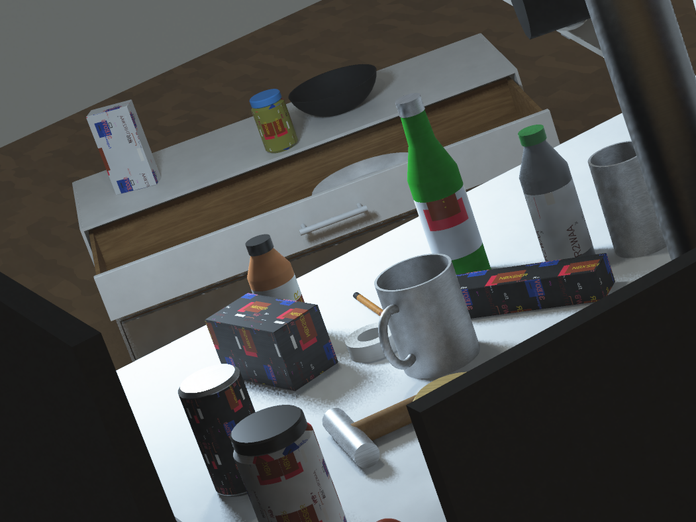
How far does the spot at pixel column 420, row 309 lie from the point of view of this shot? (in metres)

2.33 m.

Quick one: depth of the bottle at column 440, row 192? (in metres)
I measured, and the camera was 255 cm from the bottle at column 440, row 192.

2.55 m.

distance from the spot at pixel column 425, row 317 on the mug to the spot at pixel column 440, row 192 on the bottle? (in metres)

0.23 m.

